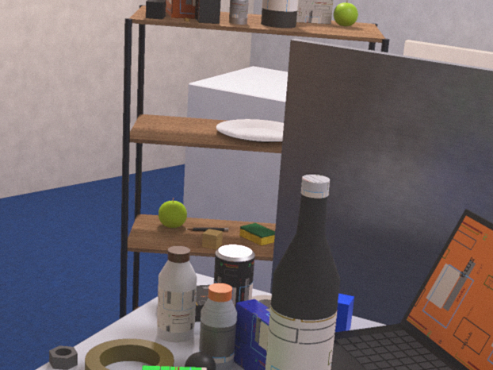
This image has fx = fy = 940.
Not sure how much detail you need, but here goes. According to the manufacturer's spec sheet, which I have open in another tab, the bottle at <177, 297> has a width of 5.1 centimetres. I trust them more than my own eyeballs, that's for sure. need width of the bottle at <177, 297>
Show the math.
Actual size = 5.1 cm (your figure)
Answer: 5.1 cm
